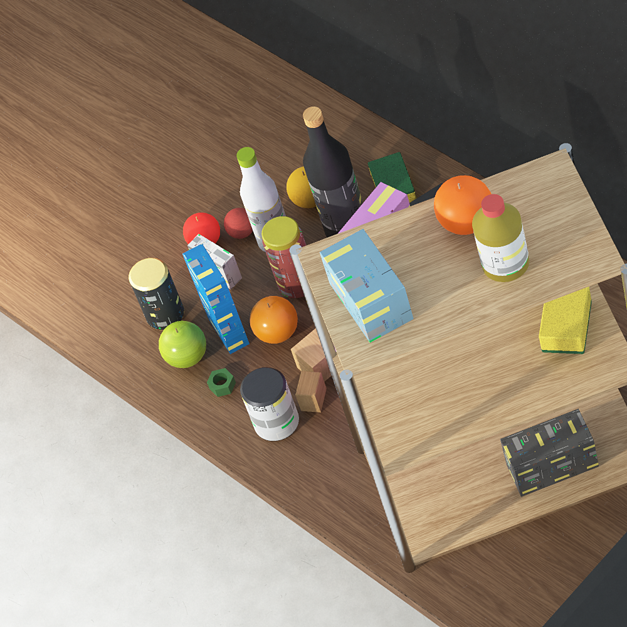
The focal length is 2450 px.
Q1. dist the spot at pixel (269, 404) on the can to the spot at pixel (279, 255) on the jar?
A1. 0.27 m.

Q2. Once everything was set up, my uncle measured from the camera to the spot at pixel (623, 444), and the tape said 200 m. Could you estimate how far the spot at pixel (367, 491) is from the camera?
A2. 3.83 m.

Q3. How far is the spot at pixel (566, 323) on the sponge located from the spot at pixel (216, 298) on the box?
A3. 0.63 m.

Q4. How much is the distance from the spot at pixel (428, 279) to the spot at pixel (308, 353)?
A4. 0.6 m.

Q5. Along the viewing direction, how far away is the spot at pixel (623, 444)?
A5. That 200 m doesn't fit this picture. I'd estimate 3.78 m.

